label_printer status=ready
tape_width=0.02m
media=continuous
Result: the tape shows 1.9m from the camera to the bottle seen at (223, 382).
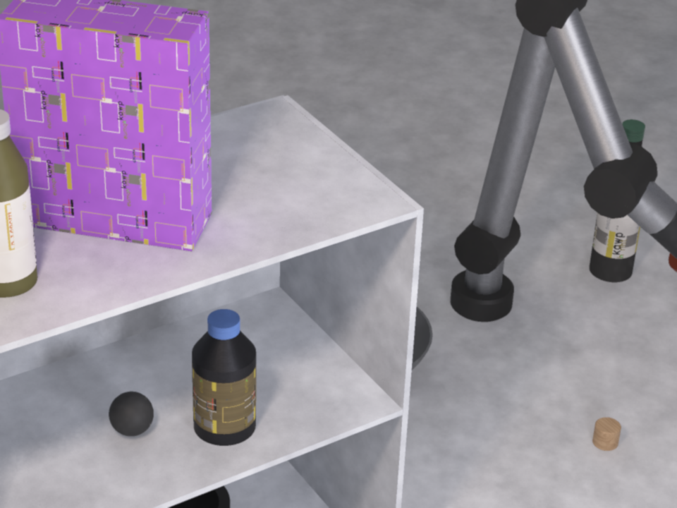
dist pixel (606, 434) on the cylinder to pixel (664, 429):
0.12m
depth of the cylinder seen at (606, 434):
2.42m
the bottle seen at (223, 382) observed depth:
1.9m
